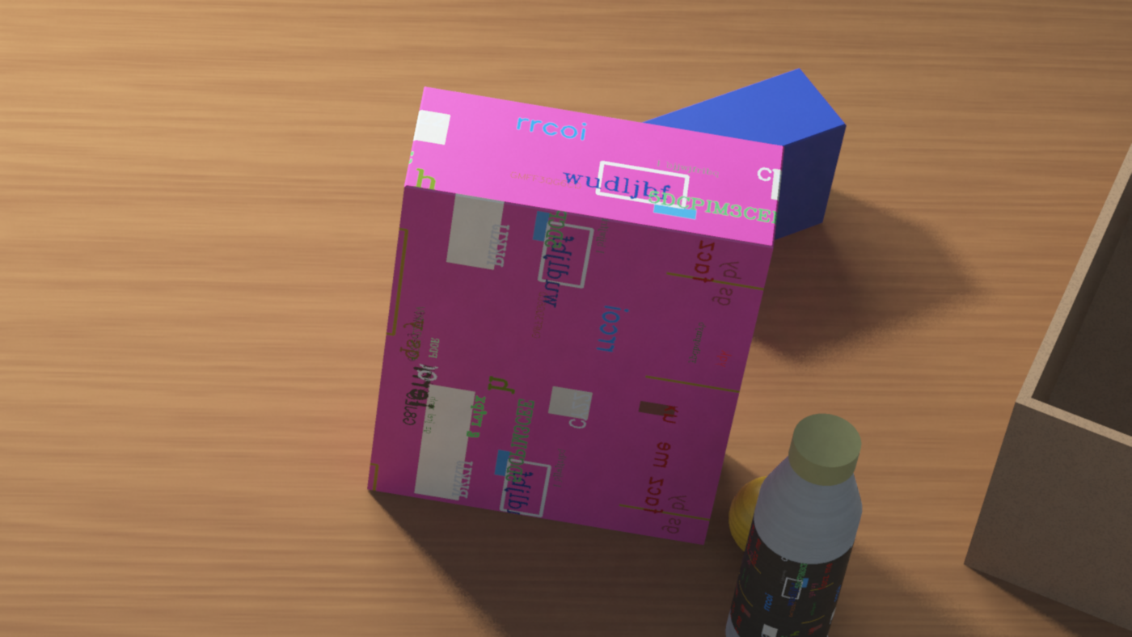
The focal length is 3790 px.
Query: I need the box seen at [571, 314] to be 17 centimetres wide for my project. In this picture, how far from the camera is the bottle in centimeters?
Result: roughly 165 centimetres
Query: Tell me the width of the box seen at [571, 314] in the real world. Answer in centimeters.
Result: roughly 16 centimetres
